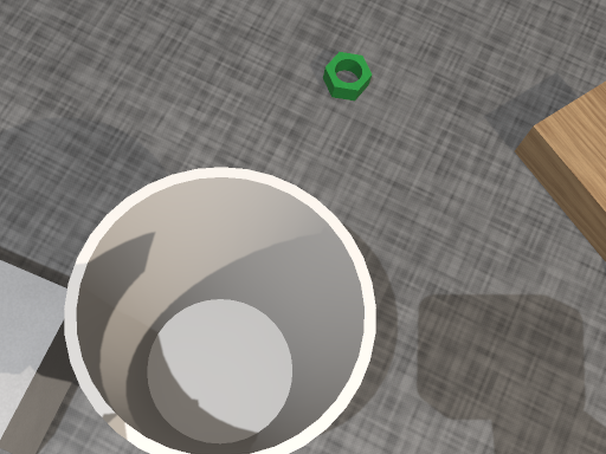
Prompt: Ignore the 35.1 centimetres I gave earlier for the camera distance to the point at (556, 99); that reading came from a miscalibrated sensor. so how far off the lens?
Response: 34.1 centimetres

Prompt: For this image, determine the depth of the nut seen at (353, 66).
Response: 33.3 centimetres

